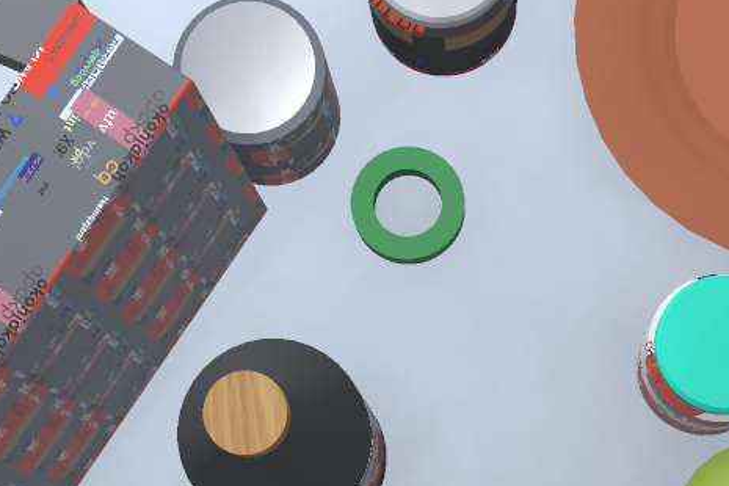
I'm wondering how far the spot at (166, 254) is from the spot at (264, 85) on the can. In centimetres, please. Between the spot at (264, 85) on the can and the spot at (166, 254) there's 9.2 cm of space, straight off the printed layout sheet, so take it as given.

9.2 cm

